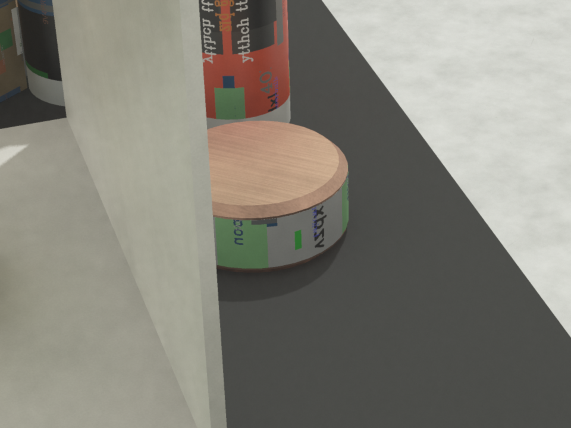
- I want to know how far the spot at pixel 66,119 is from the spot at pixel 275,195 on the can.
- That's roughly 17.4 cm.
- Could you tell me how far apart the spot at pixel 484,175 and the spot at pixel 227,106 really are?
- Close to 126.2 cm.
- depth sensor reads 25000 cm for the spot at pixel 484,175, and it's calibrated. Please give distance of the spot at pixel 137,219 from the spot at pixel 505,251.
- Straight line: 17.1 cm.
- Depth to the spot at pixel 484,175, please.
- That 25000 cm doesn't fit this picture. I'd estimate 196.2 cm.
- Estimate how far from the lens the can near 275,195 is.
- I'd say 63.7 cm.
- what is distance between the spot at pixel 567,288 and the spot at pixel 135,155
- Approximately 123.3 cm.
